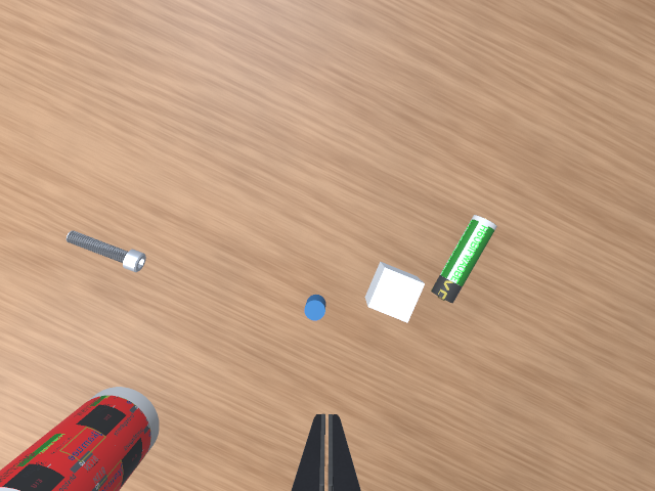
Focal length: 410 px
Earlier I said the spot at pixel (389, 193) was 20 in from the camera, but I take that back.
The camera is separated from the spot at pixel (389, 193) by 12 in.
